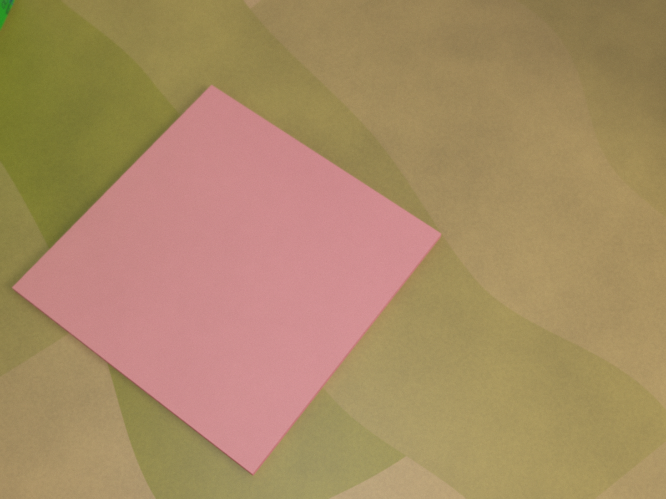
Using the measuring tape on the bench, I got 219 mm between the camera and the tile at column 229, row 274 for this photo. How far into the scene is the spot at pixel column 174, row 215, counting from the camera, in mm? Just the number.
226

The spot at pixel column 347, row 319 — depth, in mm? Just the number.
214

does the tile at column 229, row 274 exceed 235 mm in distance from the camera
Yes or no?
no

